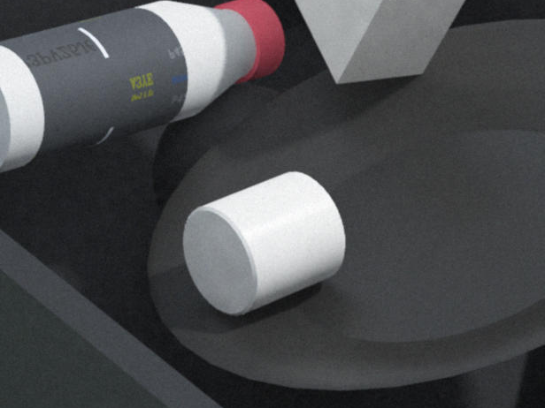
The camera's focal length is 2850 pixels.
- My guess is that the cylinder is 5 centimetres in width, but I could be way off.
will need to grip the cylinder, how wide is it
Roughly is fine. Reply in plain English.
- Approximately 4 centimetres.
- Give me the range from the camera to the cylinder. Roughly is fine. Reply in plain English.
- It's 92 centimetres away.
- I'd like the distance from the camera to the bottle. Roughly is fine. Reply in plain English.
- It's 98 centimetres away.
